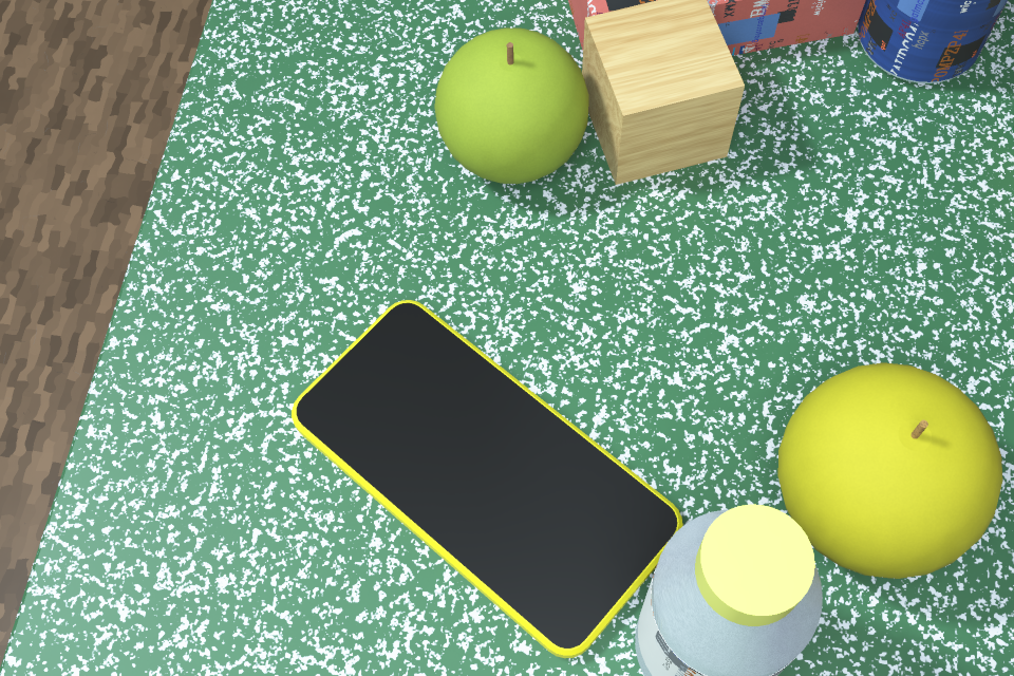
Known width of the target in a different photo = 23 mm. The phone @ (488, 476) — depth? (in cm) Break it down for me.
True size ≈ 6.8 cm
Endpoints: (425, 543), (545, 403)
Apparent size = √((545 - 425)² + (543 - 403)²) = 184 px
Focal length ≈ 1220 px
Depth = focal length × true size / apparent size = 1220 × 6.8 / 184 = 45.1 cm
